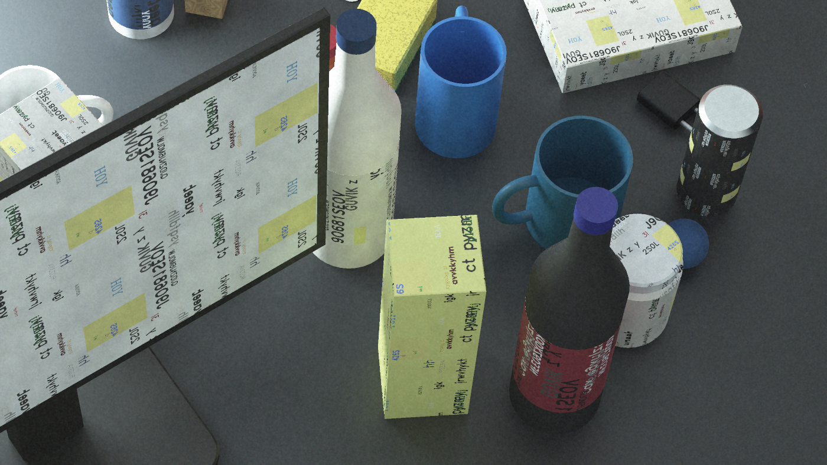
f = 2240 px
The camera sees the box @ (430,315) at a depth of 1.68 m.
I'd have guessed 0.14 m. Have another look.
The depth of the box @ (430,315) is 1.68 m.
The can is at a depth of 1.85 m.
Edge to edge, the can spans 0.05 m.
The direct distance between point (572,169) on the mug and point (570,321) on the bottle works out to 0.3 m.
